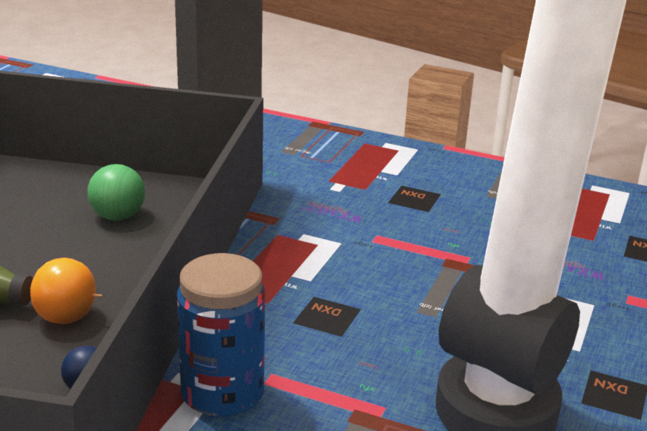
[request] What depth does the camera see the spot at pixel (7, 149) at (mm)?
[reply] approx. 1298 millimeters
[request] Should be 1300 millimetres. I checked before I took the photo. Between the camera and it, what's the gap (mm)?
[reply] 1300 millimeters
